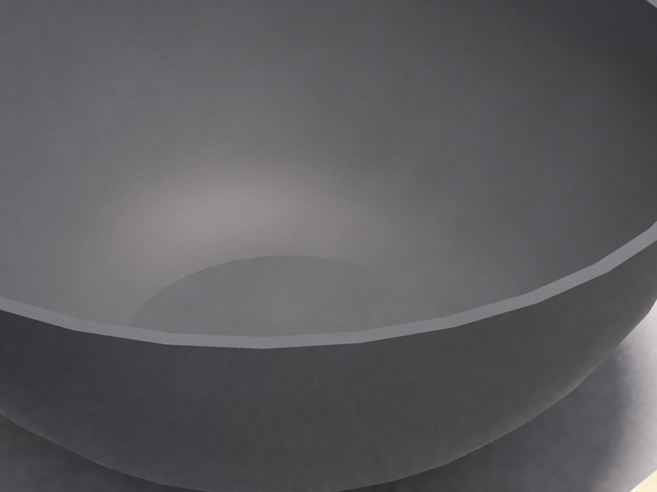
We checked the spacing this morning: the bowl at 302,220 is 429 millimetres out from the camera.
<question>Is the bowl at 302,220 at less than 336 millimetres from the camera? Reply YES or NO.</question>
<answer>NO</answer>
